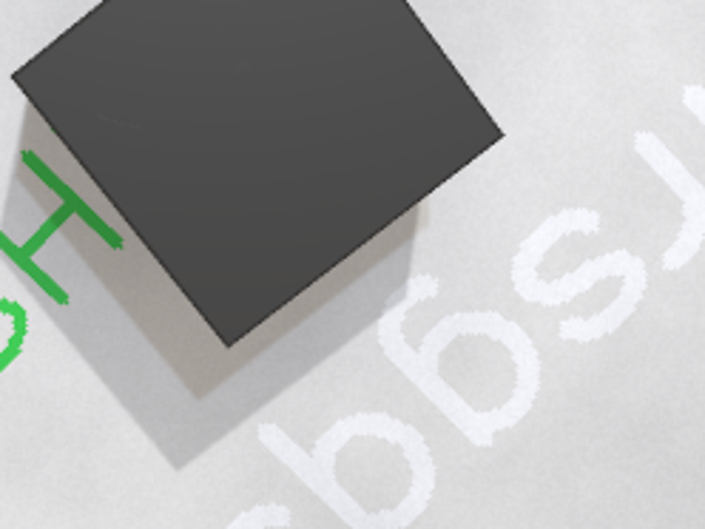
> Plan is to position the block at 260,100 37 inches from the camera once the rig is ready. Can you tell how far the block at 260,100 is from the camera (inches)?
Roughly 7.3 inches
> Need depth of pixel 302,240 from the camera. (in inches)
Roughly 7.5 inches
